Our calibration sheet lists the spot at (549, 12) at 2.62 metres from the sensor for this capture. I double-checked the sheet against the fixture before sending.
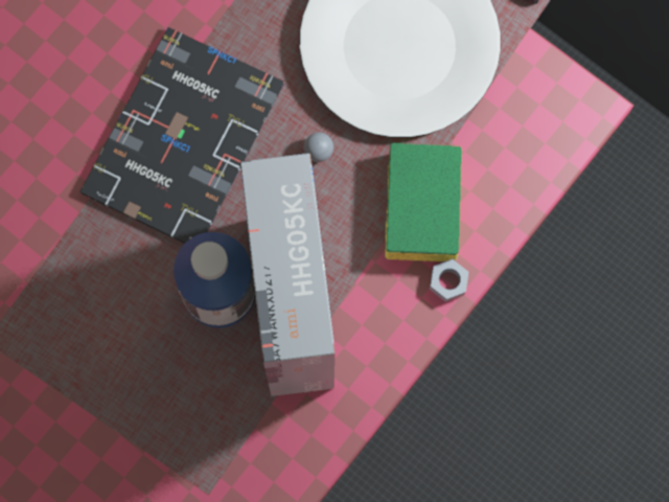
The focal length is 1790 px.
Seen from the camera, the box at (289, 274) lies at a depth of 1.45 metres.
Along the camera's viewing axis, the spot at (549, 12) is 2.62 metres out.
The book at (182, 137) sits 1.67 metres from the camera.
